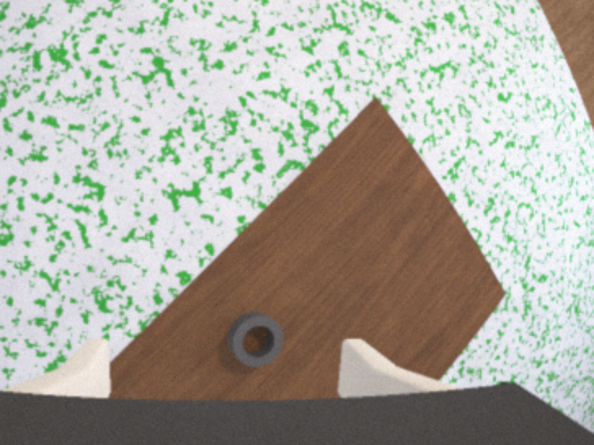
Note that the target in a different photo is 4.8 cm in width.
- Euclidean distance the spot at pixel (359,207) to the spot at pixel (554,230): 33.9 cm
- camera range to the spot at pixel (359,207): 51 cm
